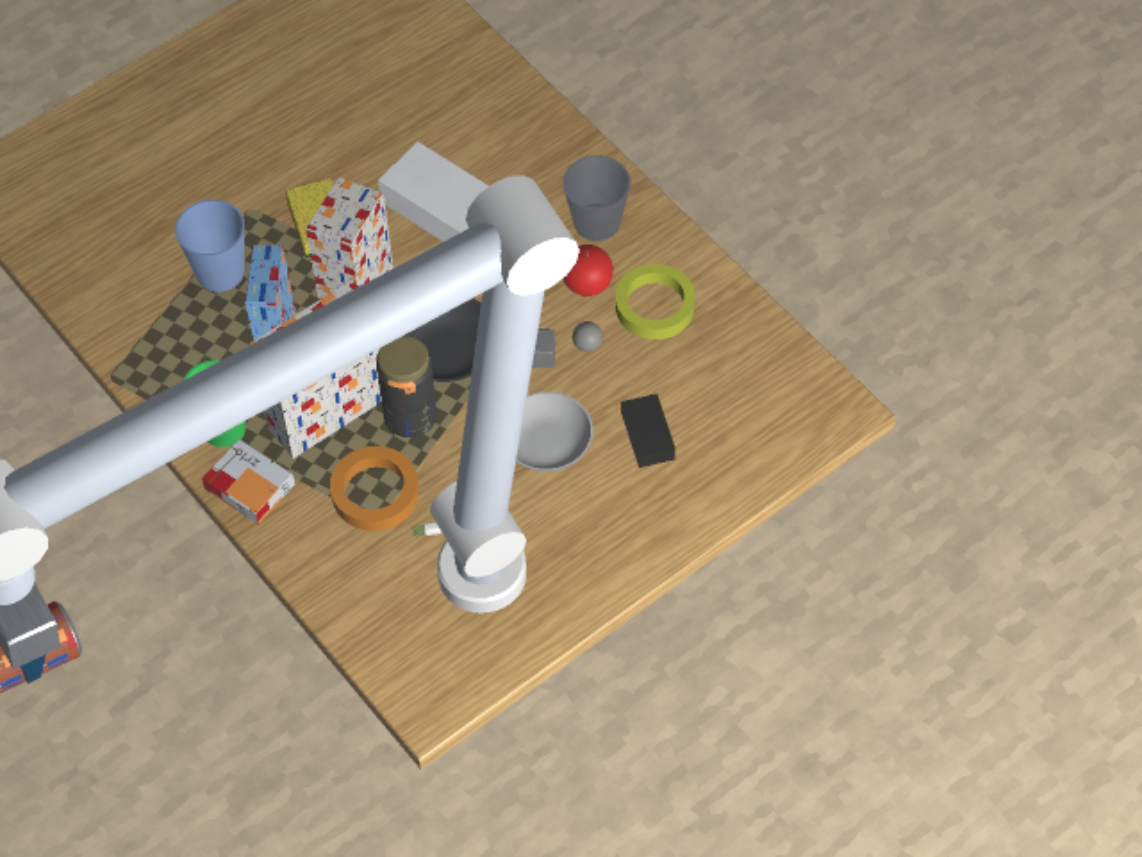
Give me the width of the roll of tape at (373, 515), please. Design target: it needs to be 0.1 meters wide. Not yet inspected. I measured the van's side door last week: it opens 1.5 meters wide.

0.11 meters

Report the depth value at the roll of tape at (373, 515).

3.05 meters

